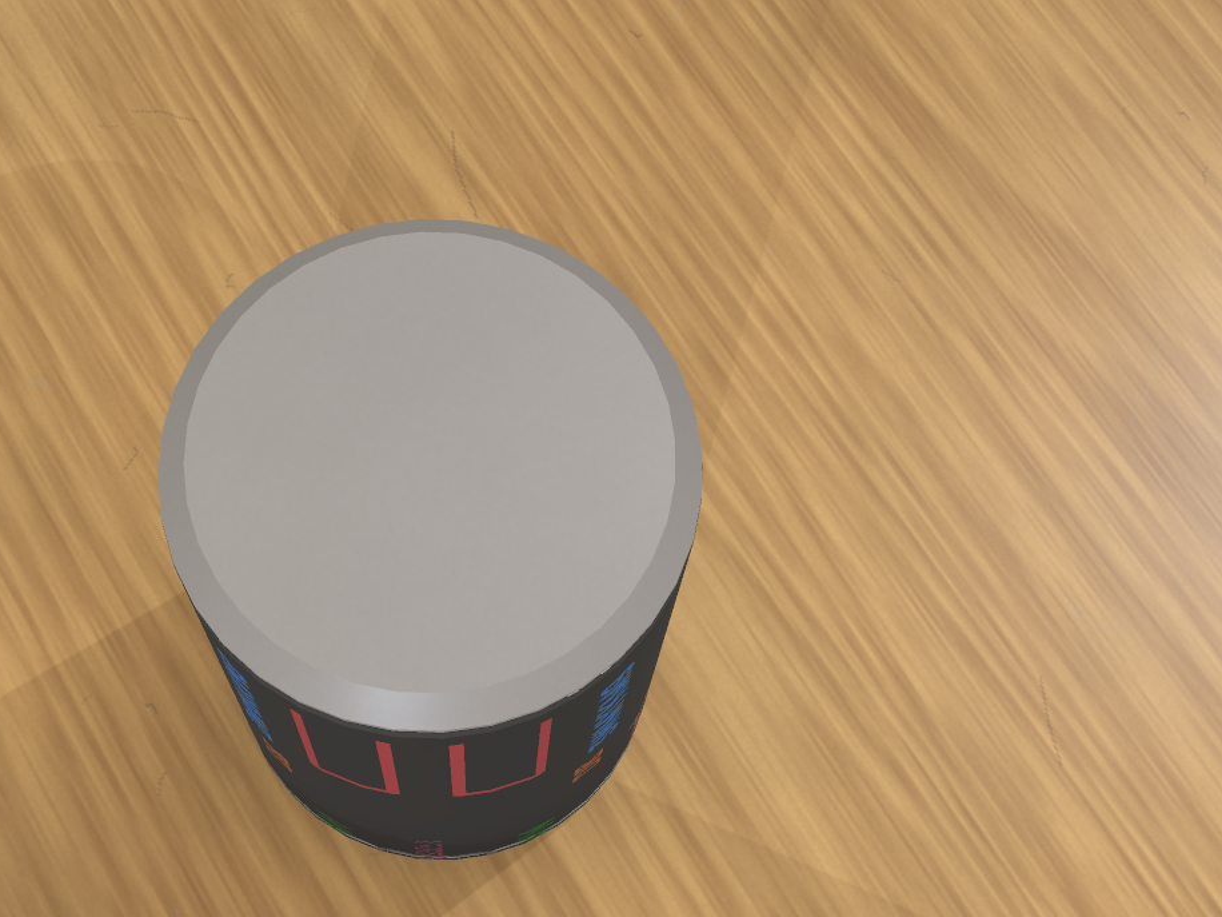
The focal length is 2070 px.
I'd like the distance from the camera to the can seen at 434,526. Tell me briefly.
274 mm.
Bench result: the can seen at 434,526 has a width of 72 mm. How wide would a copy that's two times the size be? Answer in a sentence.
That comes to 144 mm.
